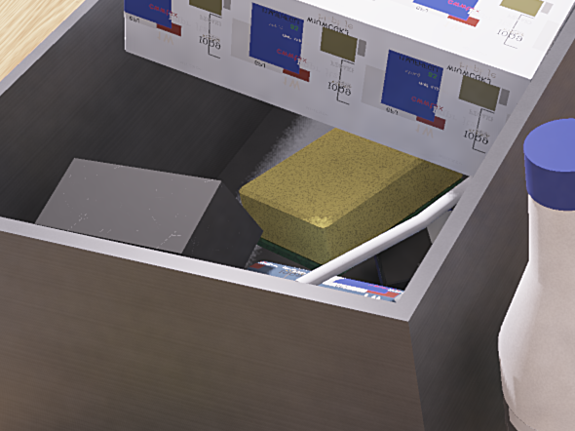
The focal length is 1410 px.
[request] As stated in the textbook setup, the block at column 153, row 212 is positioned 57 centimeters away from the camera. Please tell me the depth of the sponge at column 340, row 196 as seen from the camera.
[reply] 62.3 centimeters.
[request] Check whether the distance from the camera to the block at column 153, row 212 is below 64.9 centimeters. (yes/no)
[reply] Yes.
